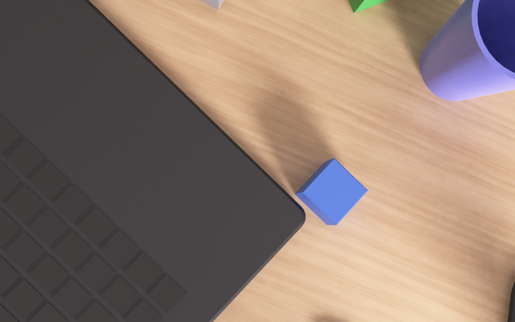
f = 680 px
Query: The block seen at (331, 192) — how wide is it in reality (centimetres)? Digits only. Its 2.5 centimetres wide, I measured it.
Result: 2.5
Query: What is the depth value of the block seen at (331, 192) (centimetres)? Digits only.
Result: 33.4
